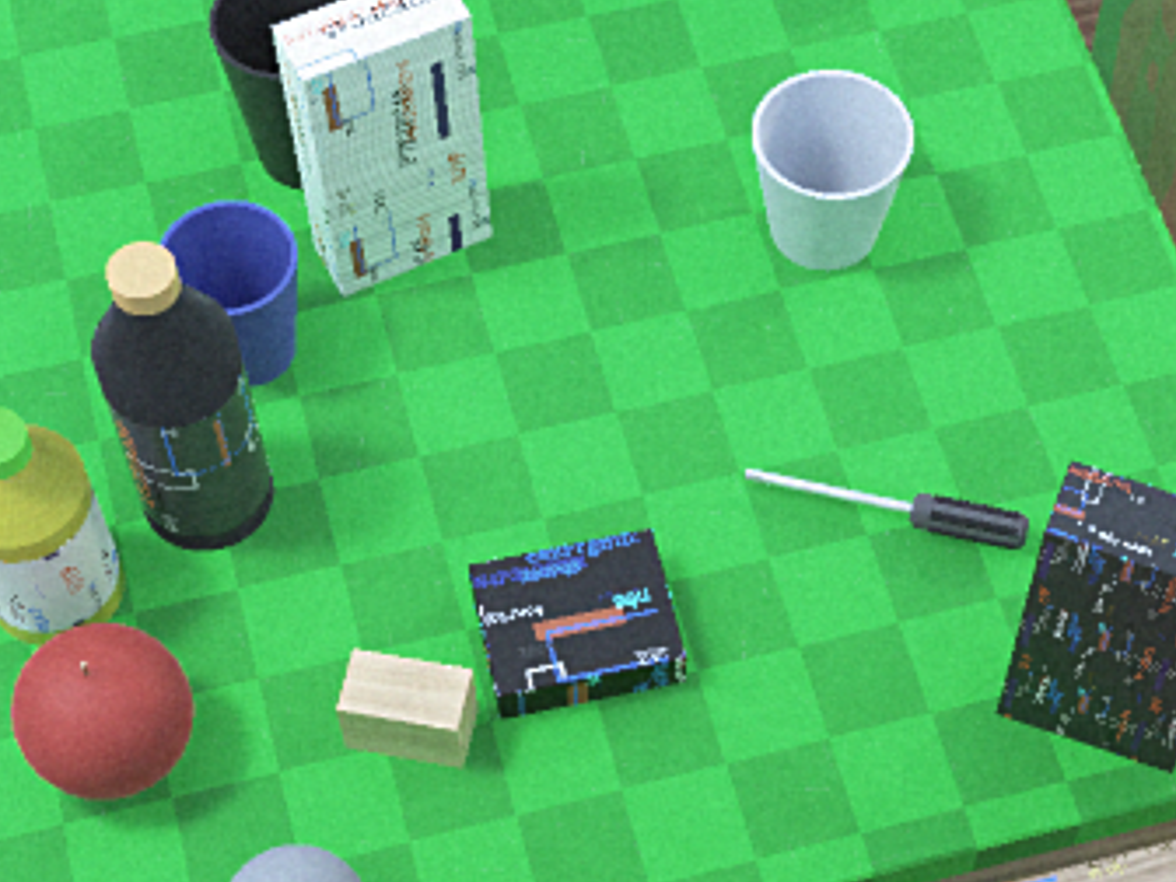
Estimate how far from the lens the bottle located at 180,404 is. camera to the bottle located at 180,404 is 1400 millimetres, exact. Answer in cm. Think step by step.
Distance from the camera: about 140.0 cm (your figure)
No estimate is needed, so the answer is 140.0 cm.
